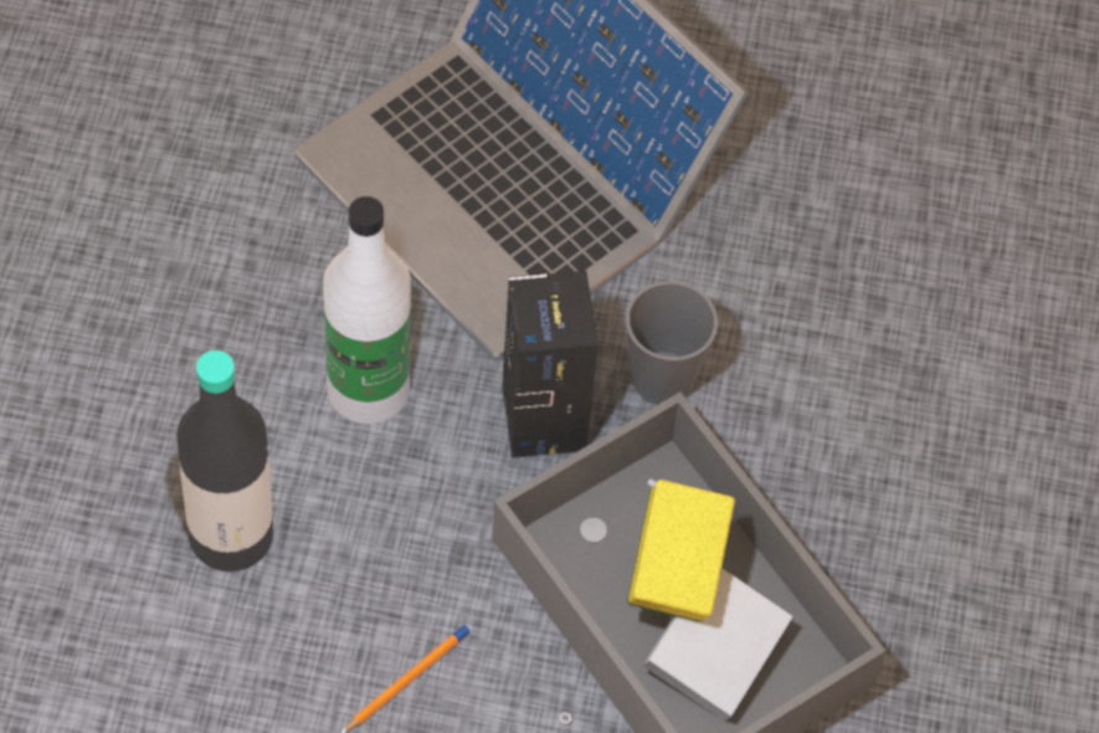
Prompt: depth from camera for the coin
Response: 2.83 m.

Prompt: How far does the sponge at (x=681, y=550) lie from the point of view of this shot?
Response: 2.71 m.

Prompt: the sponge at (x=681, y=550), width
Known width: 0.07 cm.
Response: It looks closer to 0.07 m, so I'd double-check that 0.07 cm.

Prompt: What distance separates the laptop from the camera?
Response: 3.04 m.

